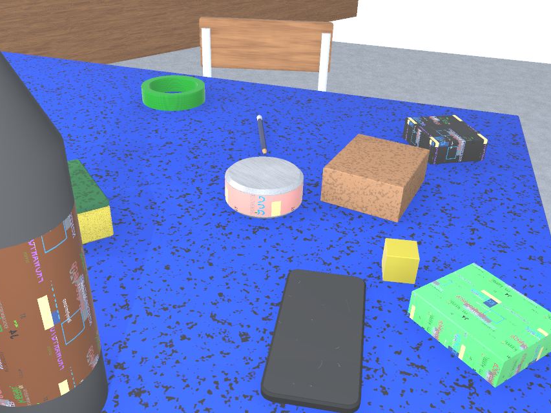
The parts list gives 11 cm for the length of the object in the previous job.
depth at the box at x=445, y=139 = 69.4 cm.
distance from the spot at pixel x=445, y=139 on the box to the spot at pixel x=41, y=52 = 365.9 cm.
